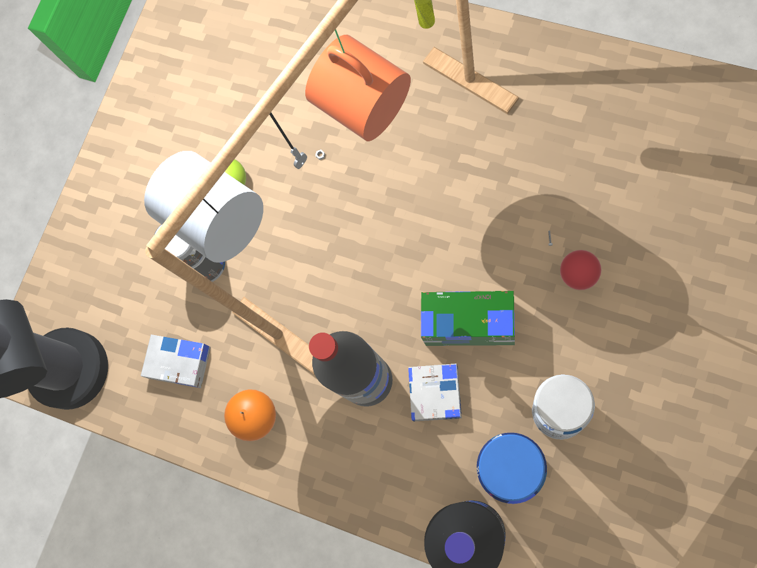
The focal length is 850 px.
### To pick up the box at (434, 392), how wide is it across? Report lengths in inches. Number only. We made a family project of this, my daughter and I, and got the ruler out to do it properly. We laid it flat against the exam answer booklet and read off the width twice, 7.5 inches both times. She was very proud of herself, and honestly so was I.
2.7

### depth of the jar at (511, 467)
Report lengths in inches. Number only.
40.9

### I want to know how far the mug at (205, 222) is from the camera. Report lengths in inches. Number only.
34.9

